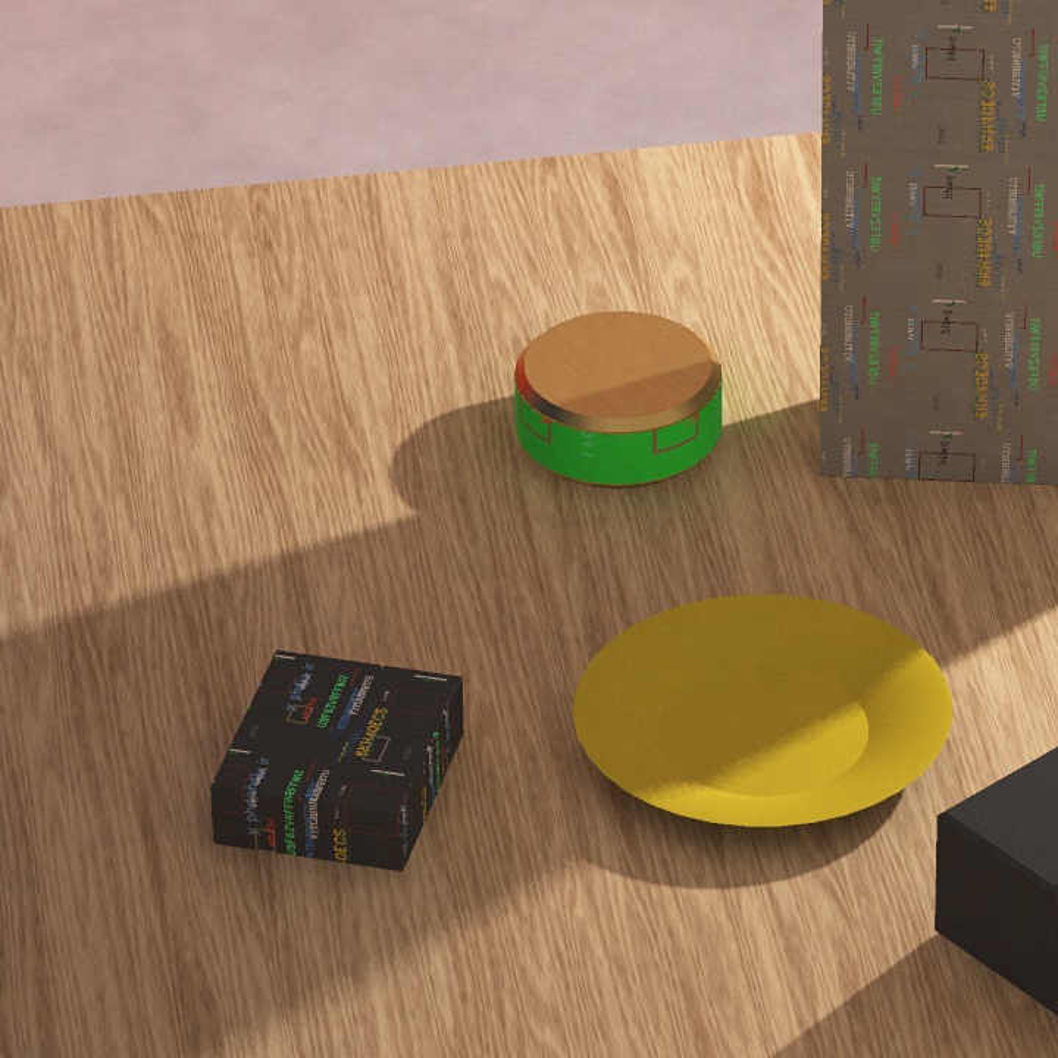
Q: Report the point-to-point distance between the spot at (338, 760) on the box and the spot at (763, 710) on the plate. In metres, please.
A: about 0.17 meters
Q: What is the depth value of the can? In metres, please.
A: about 2.81 meters
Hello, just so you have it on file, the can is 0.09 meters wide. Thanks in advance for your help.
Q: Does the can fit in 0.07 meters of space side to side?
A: no
